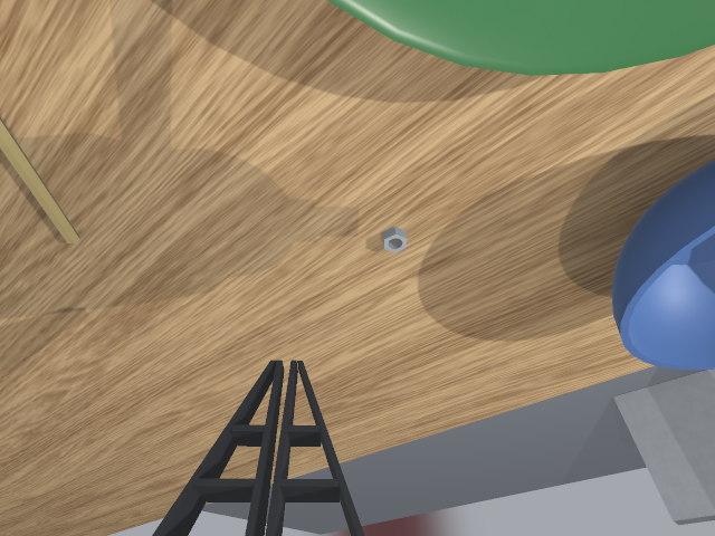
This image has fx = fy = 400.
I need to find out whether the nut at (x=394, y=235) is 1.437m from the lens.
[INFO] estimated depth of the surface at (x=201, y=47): 0.12m
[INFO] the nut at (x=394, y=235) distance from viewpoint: 0.169m
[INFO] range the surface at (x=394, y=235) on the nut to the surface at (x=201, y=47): 0.095m
